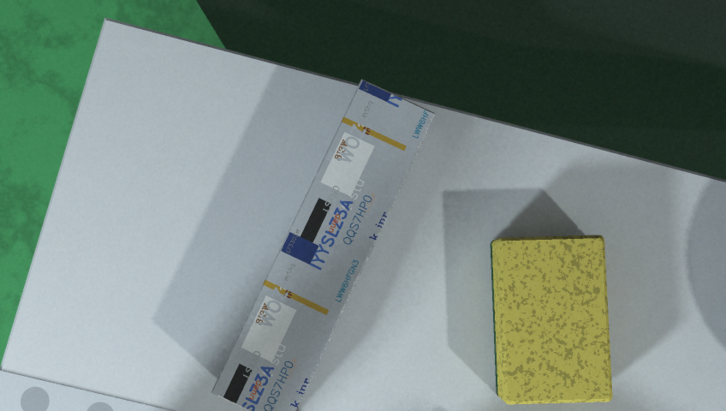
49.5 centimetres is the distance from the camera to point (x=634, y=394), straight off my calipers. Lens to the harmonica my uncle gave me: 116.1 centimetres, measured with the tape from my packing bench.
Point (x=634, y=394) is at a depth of 49.5 centimetres.
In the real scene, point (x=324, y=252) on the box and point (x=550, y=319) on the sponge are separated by 13.2 centimetres, point to point.
